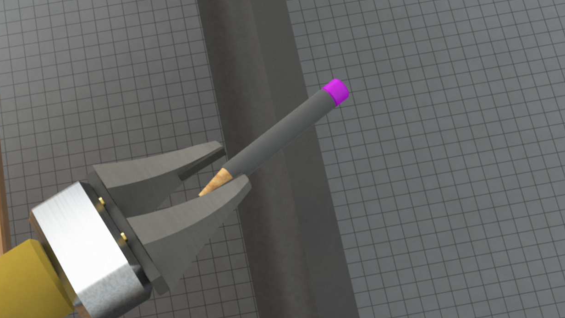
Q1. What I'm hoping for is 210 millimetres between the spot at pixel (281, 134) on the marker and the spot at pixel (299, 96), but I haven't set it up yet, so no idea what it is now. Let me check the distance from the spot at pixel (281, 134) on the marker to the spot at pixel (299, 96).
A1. 84 millimetres

